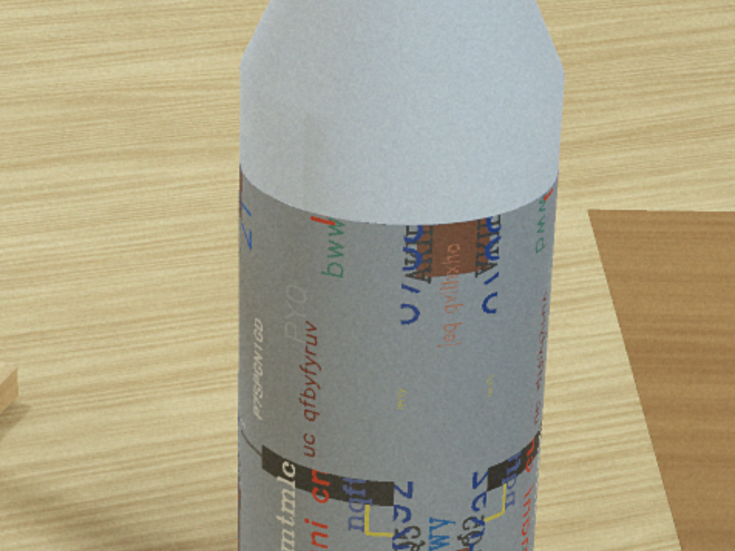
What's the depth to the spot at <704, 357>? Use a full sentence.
The spot at <704, 357> has a depth from the camera of 60.1 centimeters.
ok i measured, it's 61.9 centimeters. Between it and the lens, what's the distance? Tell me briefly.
The spot at <704, 357> is at a depth of 61.9 centimeters.
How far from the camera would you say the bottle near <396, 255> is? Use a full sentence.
Relative to the camera, the bottle near <396, 255> sits at a depth of 41 centimeters.
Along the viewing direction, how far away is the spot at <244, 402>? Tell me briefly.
The depth at the spot at <244, 402> is 44.6 centimeters.
